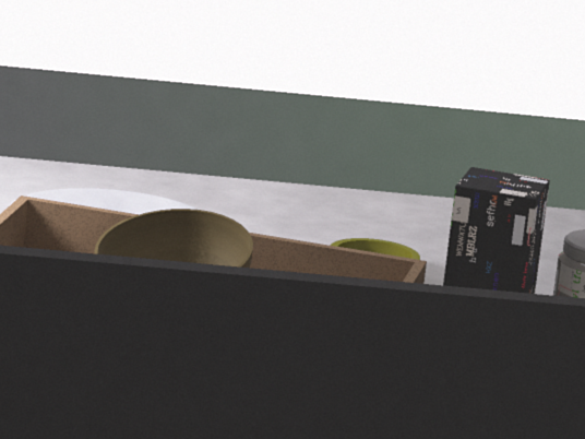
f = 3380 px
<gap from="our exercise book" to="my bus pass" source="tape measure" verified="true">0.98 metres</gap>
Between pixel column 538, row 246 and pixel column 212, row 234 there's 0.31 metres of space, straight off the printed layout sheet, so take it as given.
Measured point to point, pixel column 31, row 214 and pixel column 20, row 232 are 0.02 metres apart.
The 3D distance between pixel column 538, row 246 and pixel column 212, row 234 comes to 0.31 metres.
